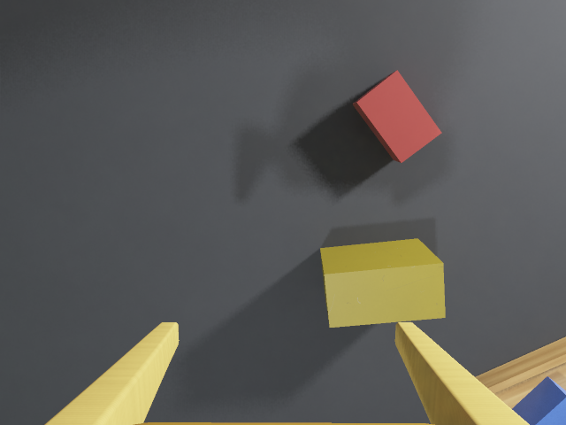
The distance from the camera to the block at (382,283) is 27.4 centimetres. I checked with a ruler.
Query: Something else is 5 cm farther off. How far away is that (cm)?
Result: 32.4 cm
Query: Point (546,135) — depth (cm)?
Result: 30.7 cm
